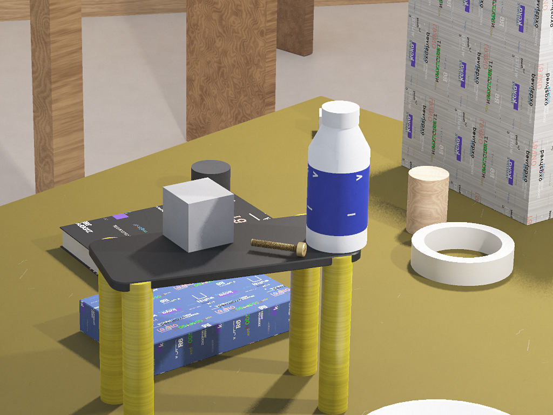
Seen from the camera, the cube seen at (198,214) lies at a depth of 1.6 m.
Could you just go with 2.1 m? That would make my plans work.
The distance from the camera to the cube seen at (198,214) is 1.6 m.
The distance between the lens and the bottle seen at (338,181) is 1.6 m.
